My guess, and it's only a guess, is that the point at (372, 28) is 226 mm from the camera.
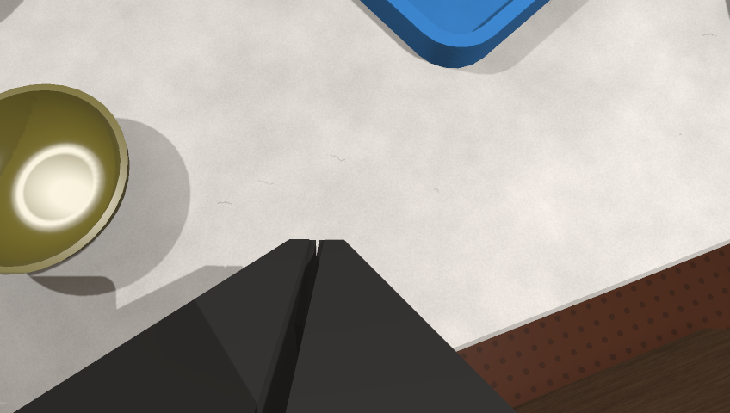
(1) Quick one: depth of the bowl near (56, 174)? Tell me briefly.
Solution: 187 mm or so.
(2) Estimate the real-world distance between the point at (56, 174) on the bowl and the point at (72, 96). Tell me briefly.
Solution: approx 36 mm
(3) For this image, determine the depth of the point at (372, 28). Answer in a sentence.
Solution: It's about 210 mm away.
